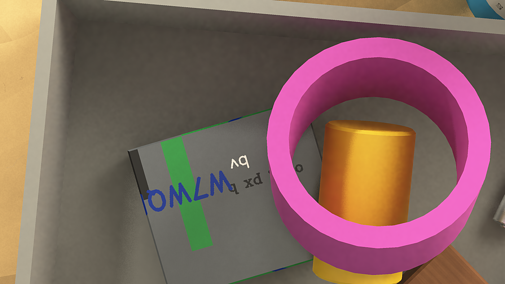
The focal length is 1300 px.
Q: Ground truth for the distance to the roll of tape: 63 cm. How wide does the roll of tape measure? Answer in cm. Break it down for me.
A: Depth = 63.0 cm, as given
Opposite edges: (268, 162), (490, 149)
Size in the image = sqrt((490 - 268)^2 + (162 - 149)^2) = 222 px
Real size = depth * size in the image / focal length = 63.0 * 222 / 1300 = 10.8 cm
